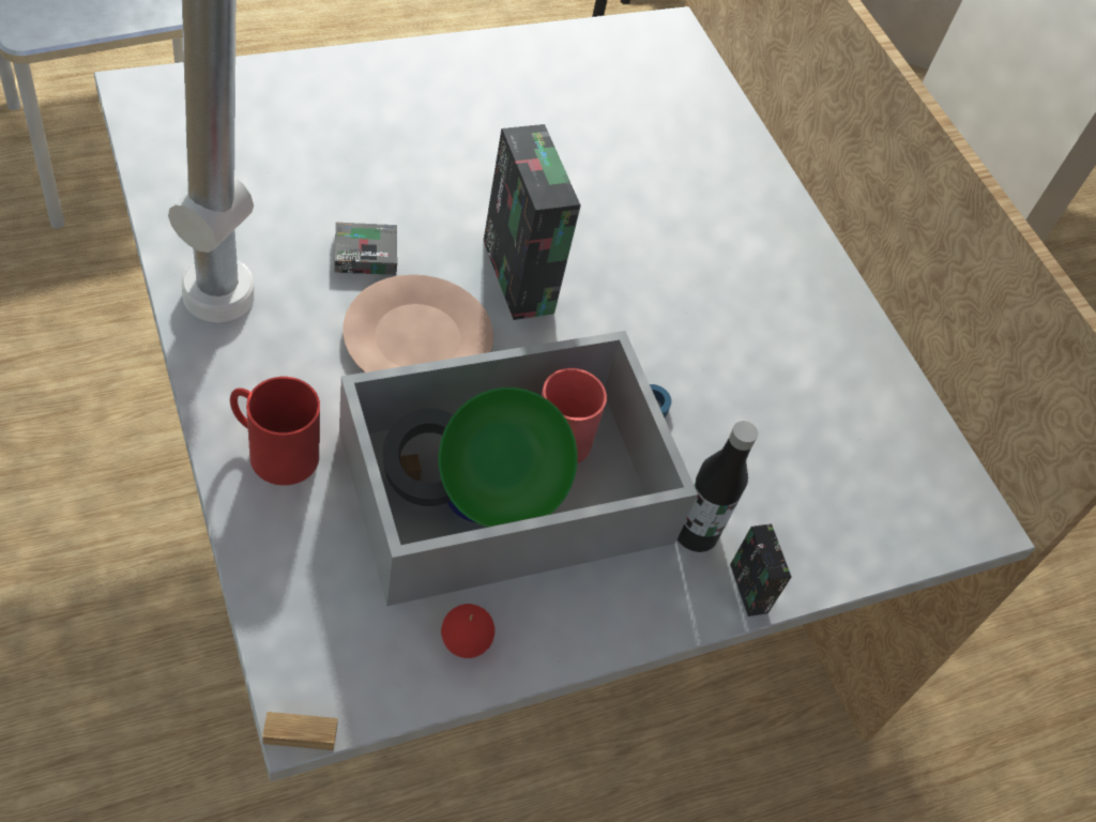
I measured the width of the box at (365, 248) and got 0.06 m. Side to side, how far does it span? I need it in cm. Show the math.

True size = 6.0 cm (as stated)
No estimate is needed, so the answer is 6.0 cm.
